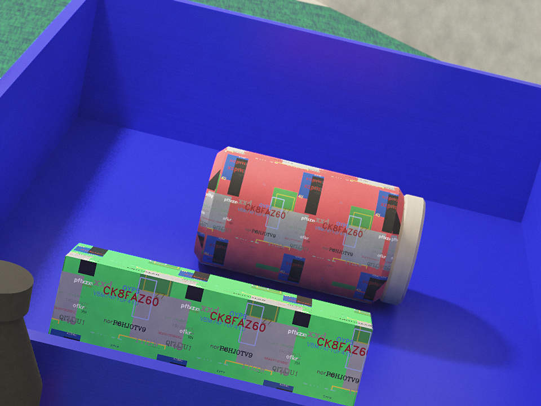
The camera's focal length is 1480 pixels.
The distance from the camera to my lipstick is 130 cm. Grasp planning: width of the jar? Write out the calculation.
Distance ≈ 101.0 cm
Opposite edges: (296, 286), (324, 170)
Apparent span = √((324 − 296)² + (286 − 170)²) = 119 px
True span = distance × apparent span ÷ focal length = 101.0 × 119 ÷ 1480 = 8.1 cm
